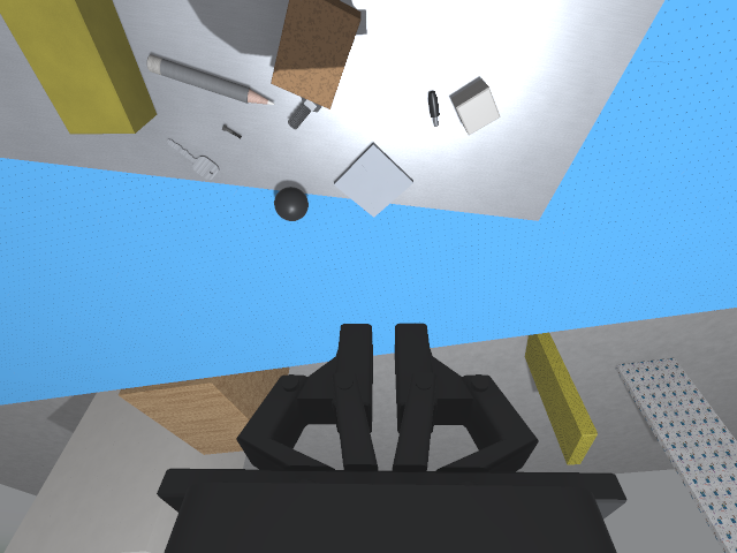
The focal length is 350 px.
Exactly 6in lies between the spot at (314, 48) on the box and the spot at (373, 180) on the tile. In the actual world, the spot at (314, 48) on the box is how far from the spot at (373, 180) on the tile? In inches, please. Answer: 6
